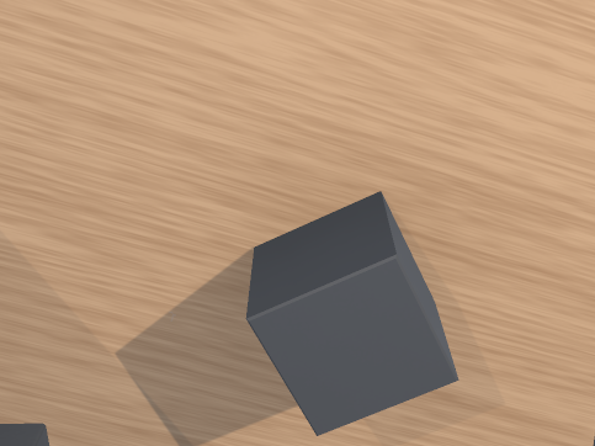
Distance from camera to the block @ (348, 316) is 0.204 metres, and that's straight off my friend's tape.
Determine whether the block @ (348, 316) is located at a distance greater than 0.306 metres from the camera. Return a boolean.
False
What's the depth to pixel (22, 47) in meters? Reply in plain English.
It's 0.217 metres away.
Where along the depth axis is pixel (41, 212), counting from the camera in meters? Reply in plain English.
That's 0.238 metres.
